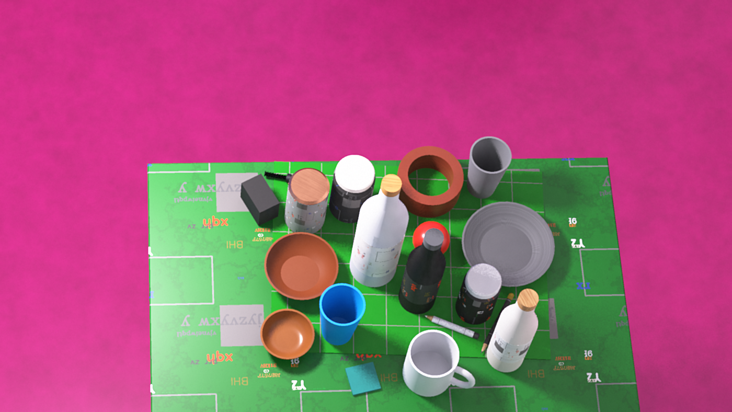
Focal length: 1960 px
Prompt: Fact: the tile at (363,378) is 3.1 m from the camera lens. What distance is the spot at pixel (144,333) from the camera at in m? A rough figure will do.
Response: 4.1 m

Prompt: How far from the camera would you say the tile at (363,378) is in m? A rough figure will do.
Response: 3.1 m

